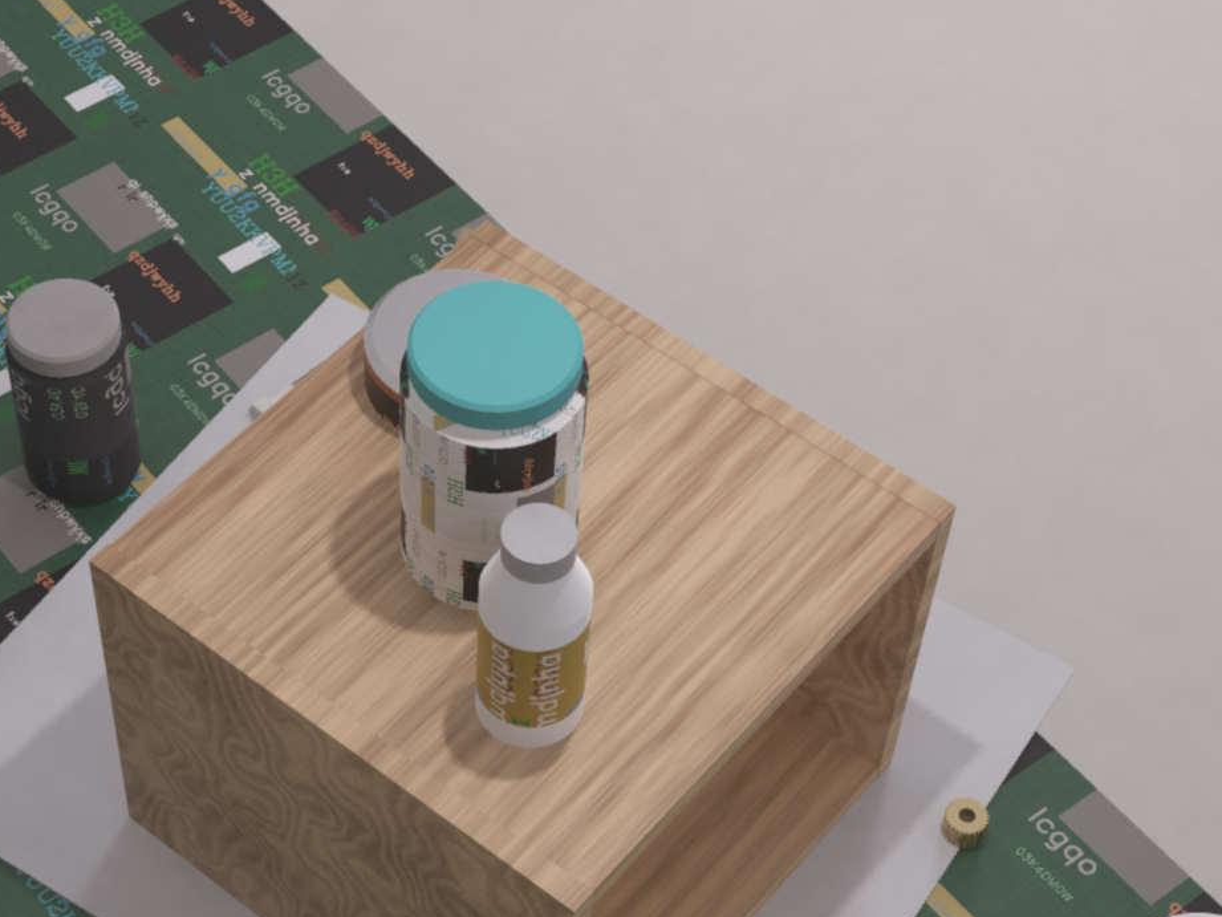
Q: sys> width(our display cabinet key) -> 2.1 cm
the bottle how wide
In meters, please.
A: 0.044
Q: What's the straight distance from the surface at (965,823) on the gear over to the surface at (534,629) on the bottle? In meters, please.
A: 0.368
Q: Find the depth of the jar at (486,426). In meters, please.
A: 1.079
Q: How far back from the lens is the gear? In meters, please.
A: 1.346
